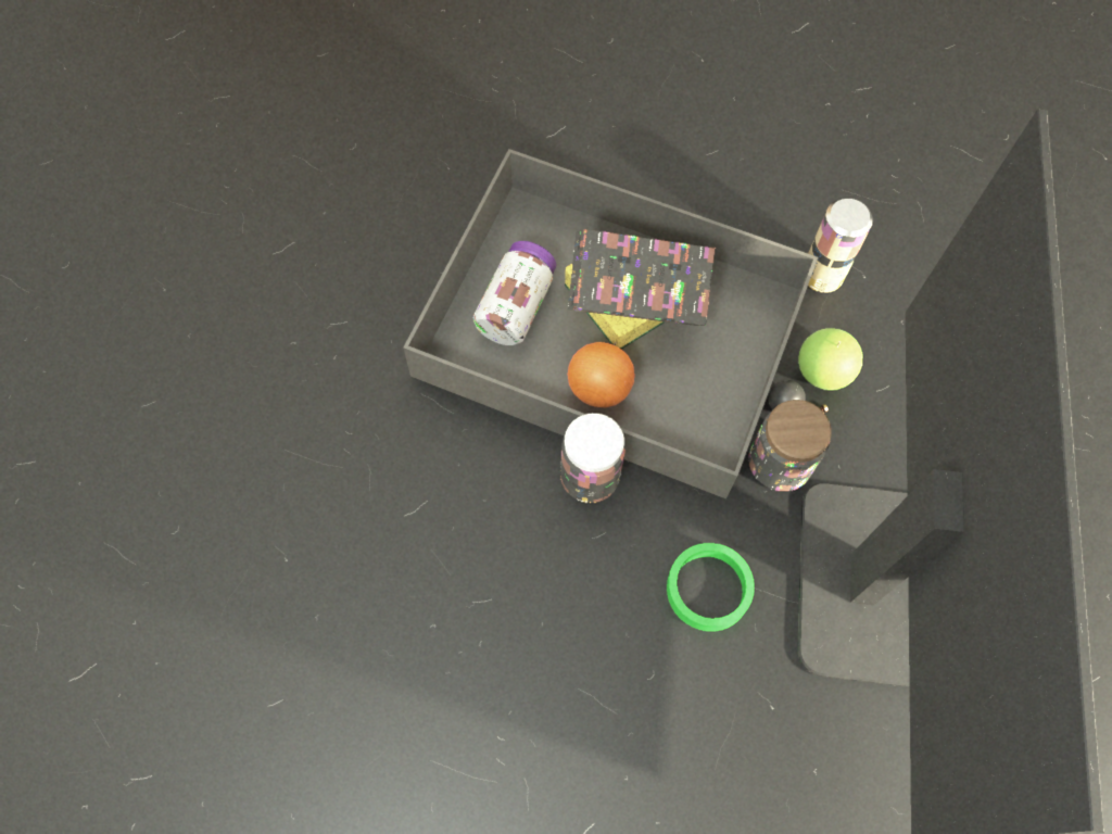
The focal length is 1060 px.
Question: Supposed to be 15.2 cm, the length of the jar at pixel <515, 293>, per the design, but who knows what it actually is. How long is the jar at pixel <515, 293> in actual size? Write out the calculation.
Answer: Depth ≈ 126.7 cm
Opposite edges: (492, 340), (539, 246)
Size in pixels = √((539 − 492)² + (340 − 246)²) = 105 px
Real size = depth × size in pixels / focal length = 126.7 × 105 / 1060 = 12.6 cm
